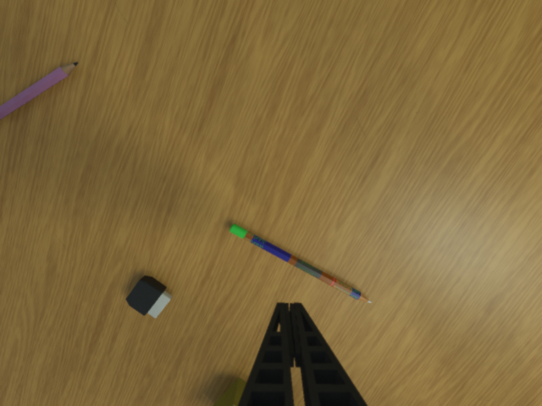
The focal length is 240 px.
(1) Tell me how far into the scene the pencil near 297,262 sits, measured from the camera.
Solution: 197 mm
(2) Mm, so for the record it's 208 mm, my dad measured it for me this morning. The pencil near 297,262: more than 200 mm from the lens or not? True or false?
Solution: true
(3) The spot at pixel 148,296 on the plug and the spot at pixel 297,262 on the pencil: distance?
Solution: 139 mm
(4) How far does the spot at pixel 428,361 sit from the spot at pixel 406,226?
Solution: 140 mm
